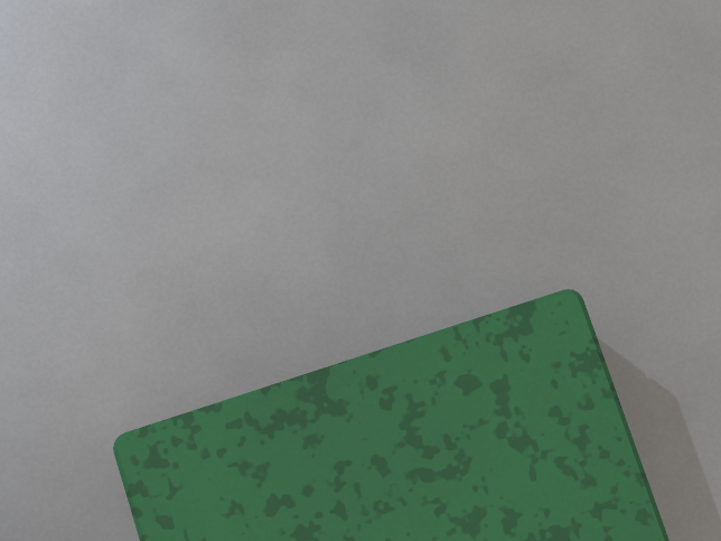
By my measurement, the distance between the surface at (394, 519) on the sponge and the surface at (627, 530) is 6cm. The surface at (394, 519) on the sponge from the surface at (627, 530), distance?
6cm

